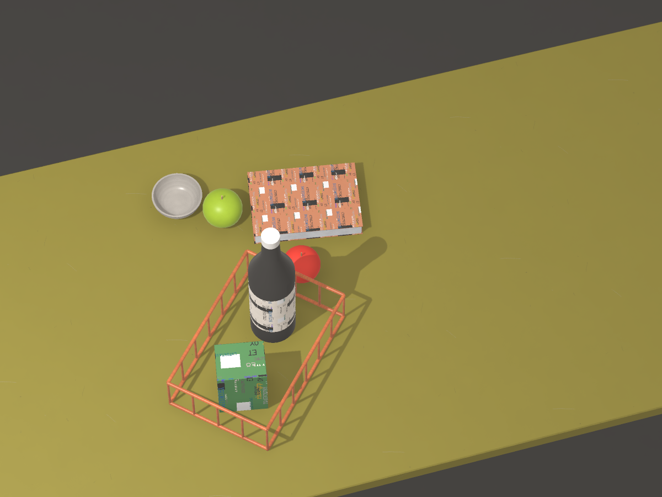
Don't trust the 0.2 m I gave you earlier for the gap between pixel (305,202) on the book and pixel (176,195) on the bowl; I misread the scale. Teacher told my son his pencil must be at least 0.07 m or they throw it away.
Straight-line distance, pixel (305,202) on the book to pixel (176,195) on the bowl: 0.23 m.
